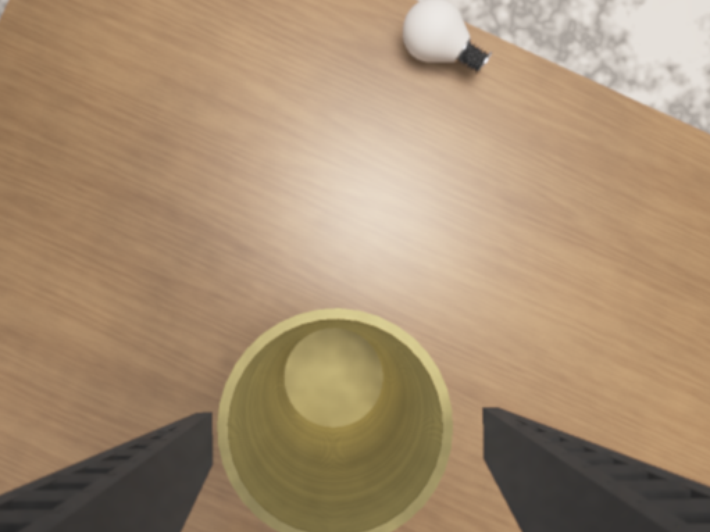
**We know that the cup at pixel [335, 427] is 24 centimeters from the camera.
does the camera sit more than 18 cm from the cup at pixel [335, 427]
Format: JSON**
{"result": true}

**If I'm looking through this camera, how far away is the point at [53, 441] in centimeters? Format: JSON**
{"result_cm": 23.8}

